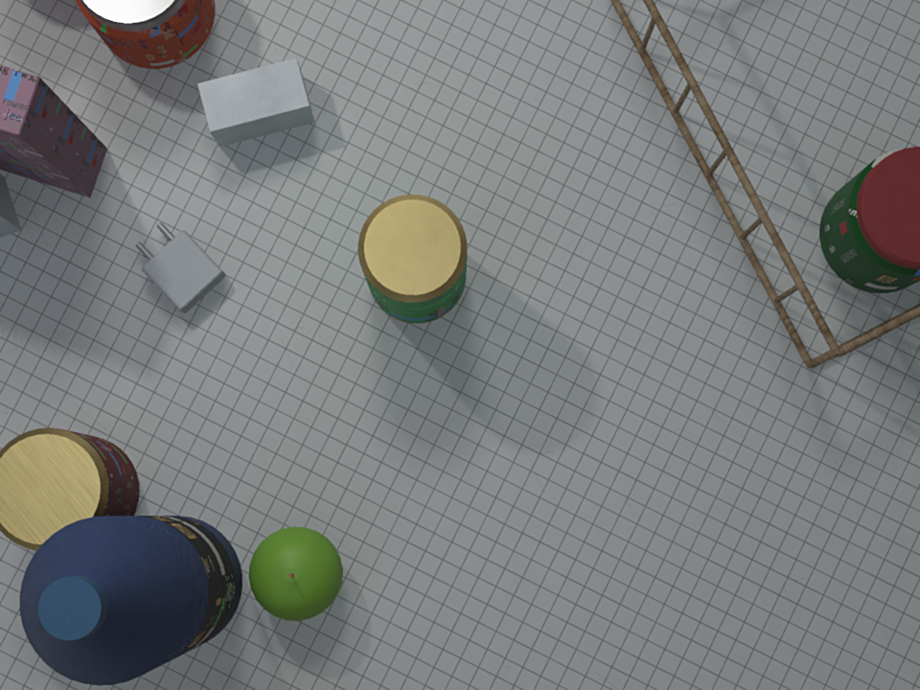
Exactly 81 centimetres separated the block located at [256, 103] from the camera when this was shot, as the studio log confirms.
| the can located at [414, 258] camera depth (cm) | 74.7 |
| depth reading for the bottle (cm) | 62.1 |
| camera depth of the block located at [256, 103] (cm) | 81 |
